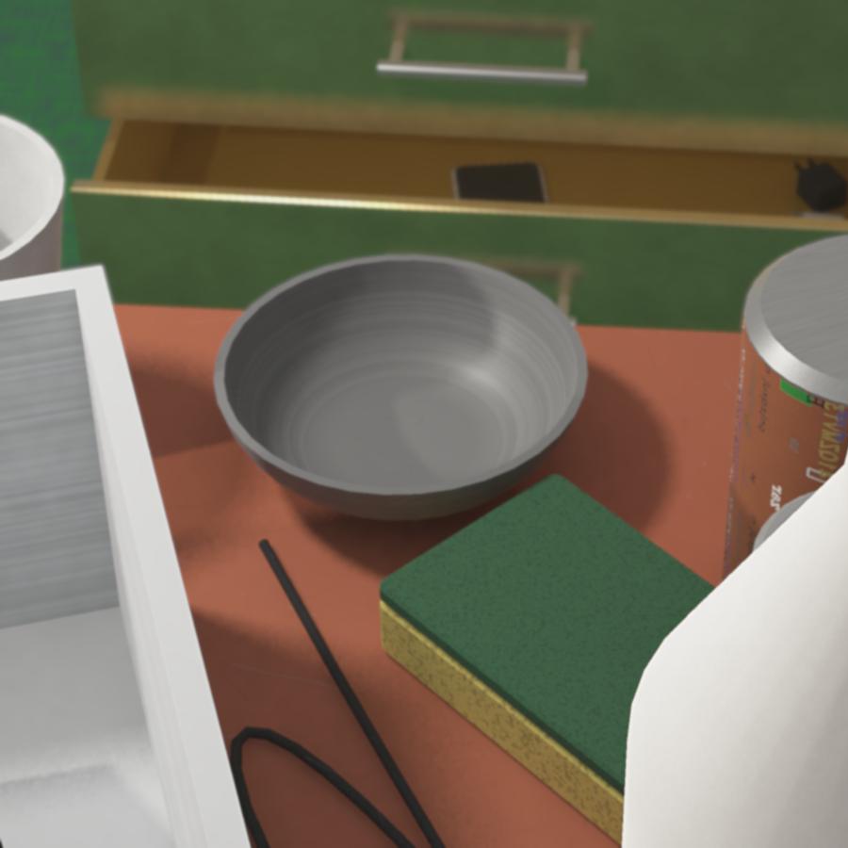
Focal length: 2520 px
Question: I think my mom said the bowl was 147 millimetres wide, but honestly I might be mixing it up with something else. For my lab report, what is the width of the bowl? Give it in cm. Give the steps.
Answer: Distance ≈ 75.8 cm
Edges: (216, 393), (585, 381)
Span in pixels = √((585 - 216)² + (393 - 381)²) = 369 px
Actual span = distance × span in pixels / focal length = 75.8 × 369 / 2520 = 11.1 cm
